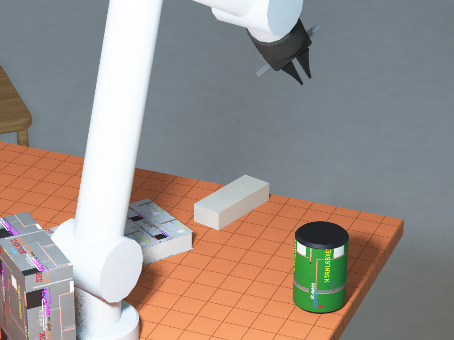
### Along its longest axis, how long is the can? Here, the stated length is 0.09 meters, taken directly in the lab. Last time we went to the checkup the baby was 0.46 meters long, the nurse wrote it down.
Based on your figure, 0.09 meters.

